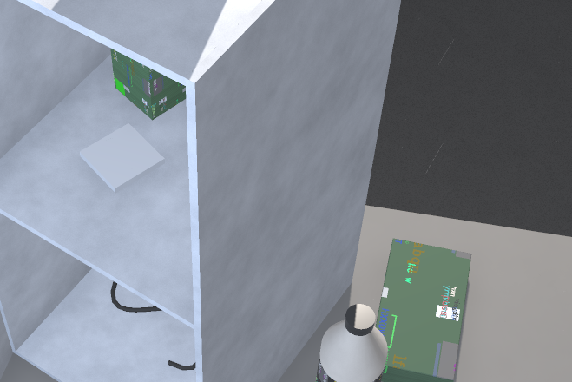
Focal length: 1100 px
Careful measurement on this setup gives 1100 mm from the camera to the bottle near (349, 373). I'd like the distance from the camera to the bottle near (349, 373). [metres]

Depth: 1.1 metres.

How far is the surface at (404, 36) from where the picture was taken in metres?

The depth is 2.699 metres.

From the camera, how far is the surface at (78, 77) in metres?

It's 1.095 metres away.

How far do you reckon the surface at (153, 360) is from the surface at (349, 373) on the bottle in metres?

I get 0.26 metres.

